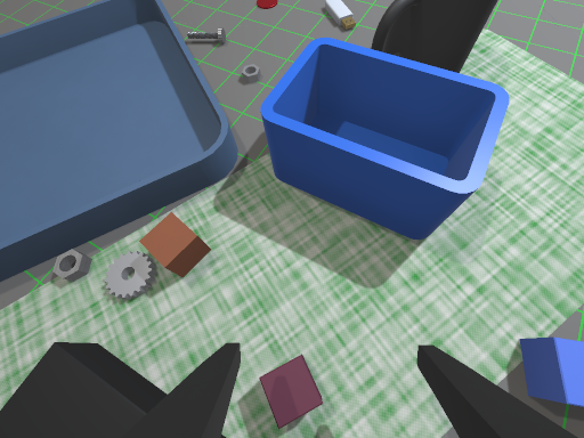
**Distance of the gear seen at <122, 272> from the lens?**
201 millimetres from the camera.

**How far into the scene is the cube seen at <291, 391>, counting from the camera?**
Approximately 147 millimetres.

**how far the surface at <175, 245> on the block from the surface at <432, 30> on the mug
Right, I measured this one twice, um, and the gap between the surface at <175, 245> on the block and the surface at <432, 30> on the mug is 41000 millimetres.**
I think there's been a mix-up: it looks like 252 millimetres, not 41000 millimetres.

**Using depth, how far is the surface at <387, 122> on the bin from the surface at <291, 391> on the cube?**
My estimate is 204 millimetres.

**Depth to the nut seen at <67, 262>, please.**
Roughly 210 millimetres.

